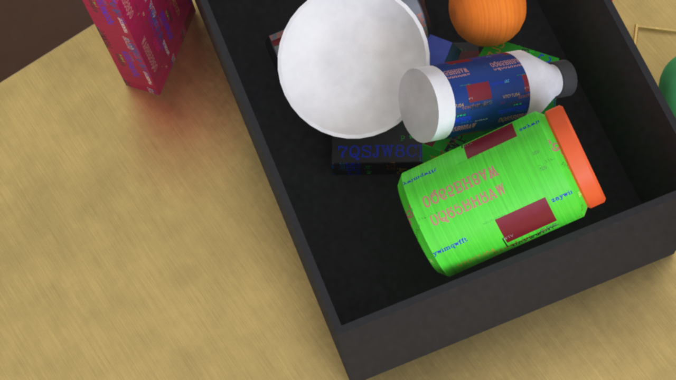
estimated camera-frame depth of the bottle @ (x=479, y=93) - 102.2 centimeters
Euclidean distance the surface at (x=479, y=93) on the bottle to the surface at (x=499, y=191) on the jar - 8.7 centimeters
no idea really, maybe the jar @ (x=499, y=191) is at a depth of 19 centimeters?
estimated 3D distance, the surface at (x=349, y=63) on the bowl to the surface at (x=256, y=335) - 24.9 centimeters
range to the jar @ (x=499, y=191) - 97.7 centimeters
